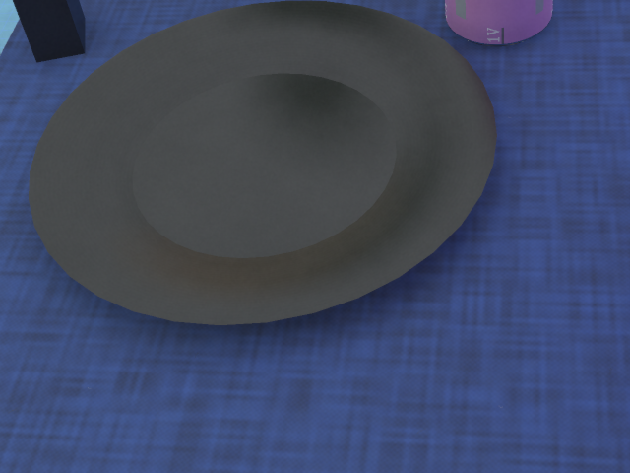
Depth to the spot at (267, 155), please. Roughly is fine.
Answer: 63 cm
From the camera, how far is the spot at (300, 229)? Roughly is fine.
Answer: 59 cm
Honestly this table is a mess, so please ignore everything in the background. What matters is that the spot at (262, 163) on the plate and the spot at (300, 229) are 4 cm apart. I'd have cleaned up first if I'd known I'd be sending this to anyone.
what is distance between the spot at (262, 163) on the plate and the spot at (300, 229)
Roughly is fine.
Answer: 4 cm
